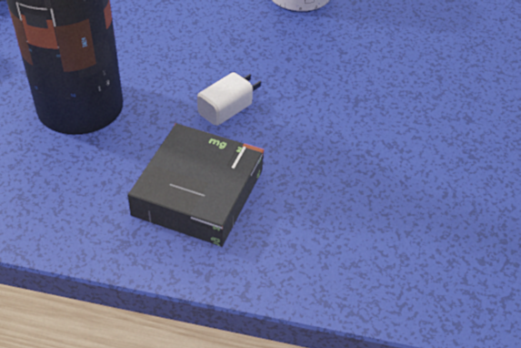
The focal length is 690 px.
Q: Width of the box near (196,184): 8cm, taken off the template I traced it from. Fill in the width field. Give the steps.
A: Real size: about 8.0 cm (from the question)
Answer: 8.0 cm
